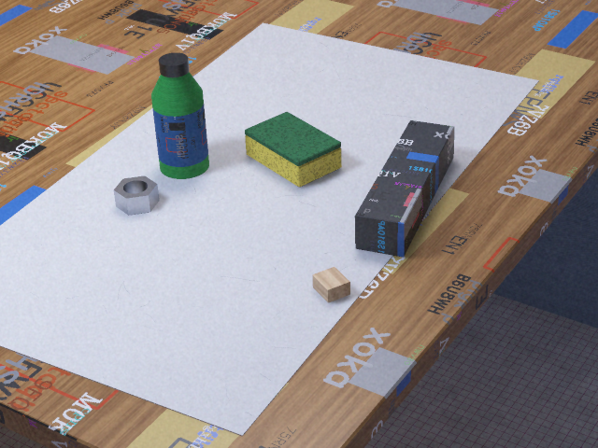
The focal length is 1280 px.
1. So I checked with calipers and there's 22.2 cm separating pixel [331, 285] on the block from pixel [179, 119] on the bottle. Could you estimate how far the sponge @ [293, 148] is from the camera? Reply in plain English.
The sponge @ [293, 148] is at a depth of 110.4 cm.
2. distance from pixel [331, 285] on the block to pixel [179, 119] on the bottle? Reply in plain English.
As the crow flies, pixel [331, 285] on the block to pixel [179, 119] on the bottle is 22.2 cm.
